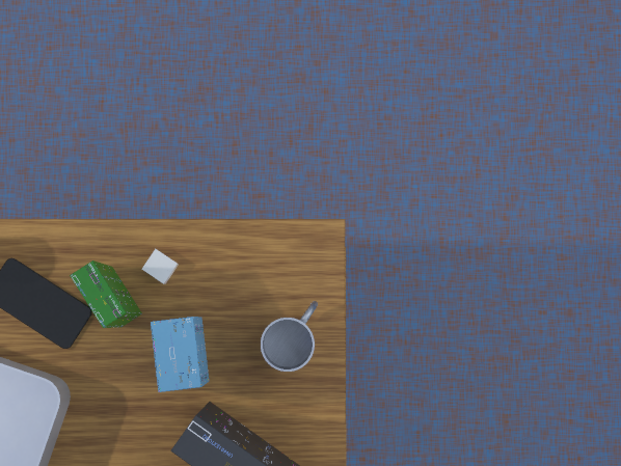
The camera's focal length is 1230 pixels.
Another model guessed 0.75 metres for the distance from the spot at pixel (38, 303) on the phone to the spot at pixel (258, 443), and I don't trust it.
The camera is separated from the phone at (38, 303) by 1.84 metres.
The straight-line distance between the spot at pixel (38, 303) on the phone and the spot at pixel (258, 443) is 0.4 metres.
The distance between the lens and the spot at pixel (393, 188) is 2.57 metres.
